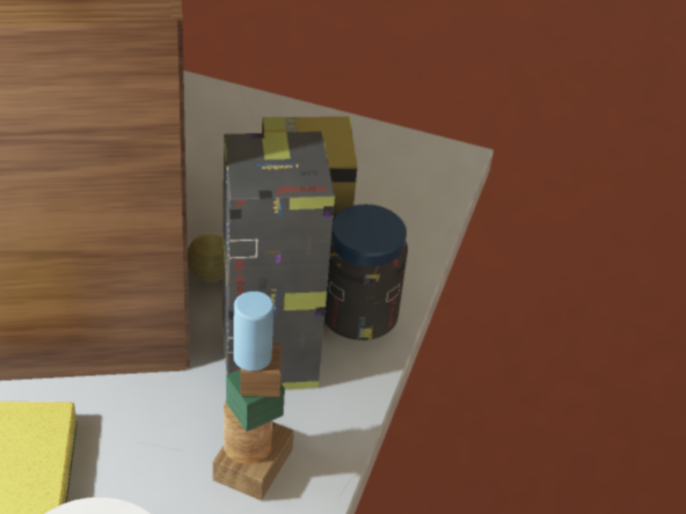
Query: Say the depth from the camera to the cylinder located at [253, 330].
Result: 86.6 cm
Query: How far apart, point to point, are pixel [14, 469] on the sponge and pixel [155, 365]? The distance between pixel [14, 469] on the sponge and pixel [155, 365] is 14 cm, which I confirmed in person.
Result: 14 cm
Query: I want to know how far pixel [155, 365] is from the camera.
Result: 96.8 cm
